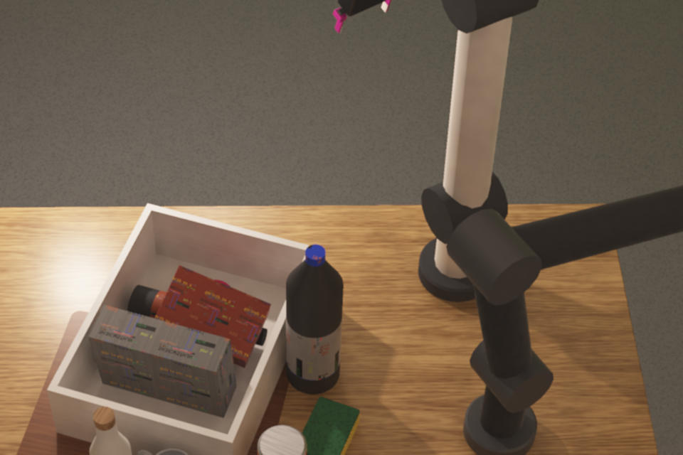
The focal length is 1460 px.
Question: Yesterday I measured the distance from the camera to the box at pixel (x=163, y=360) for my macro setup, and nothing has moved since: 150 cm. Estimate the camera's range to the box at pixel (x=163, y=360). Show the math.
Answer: Depth ≈ 150.0 cm (your figure)
No estimate is needed, so the answer is 150.0 cm.
